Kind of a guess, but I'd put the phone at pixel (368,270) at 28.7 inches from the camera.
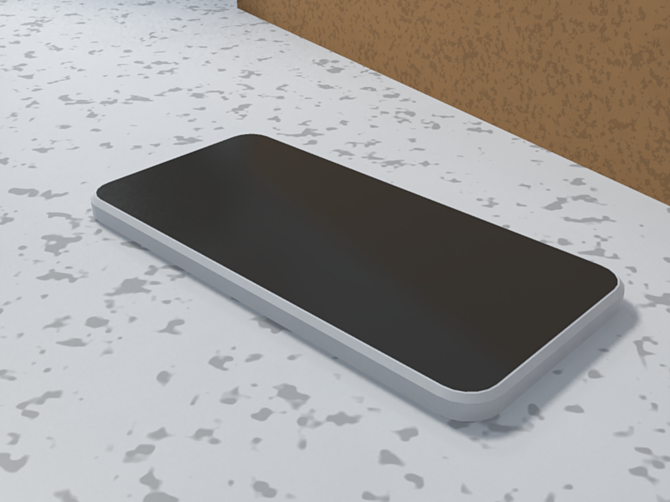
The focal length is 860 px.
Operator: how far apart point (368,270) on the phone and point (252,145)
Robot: About 3.6 inches.
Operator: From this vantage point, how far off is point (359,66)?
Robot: About 15.8 inches.
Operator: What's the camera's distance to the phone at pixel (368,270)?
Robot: About 8.9 inches.
